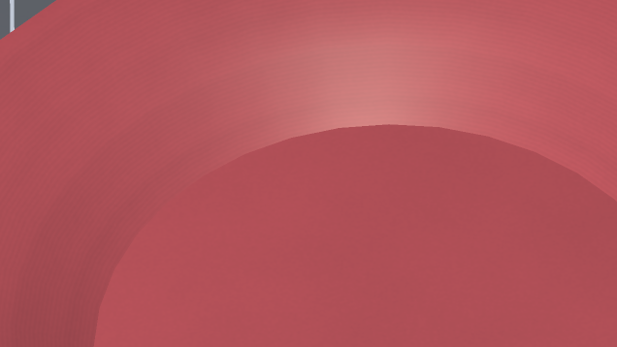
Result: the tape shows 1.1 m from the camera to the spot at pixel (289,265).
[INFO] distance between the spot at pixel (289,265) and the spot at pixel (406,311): 0.03 m.
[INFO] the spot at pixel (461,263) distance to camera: 1.1 m.
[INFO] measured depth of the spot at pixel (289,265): 1.1 m.
